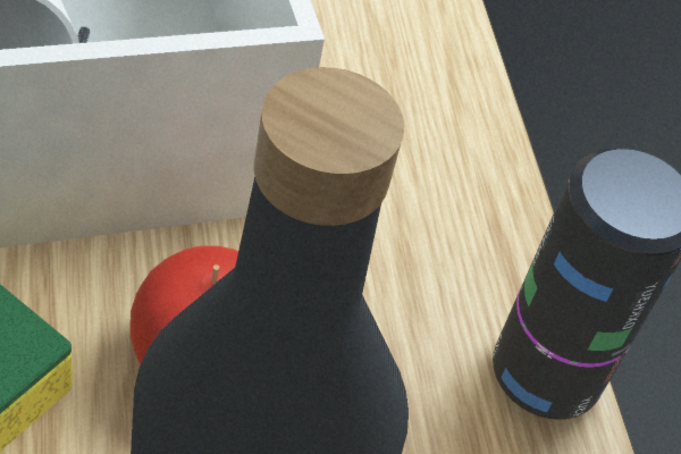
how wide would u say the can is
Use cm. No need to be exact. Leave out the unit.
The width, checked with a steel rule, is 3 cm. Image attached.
3
